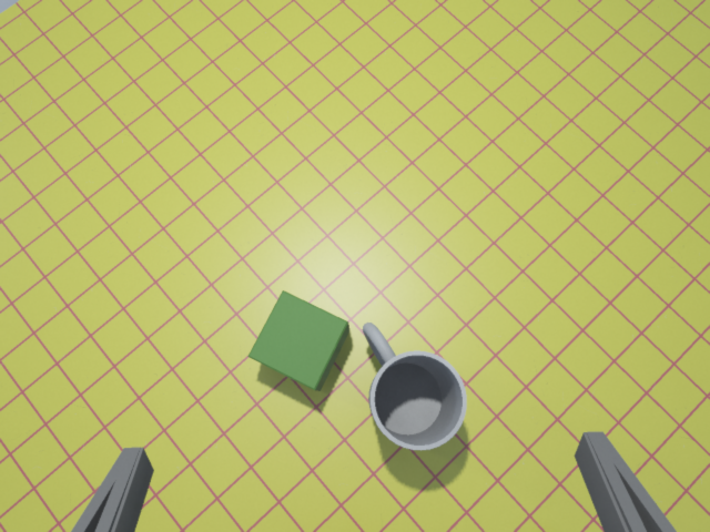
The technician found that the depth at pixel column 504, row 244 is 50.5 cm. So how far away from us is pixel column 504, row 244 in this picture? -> According to the information above, 50.5 cm.
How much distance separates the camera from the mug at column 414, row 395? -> The depth is 46.8 cm.
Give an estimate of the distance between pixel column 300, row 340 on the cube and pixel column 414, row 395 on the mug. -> Straight line: 12.1 cm.
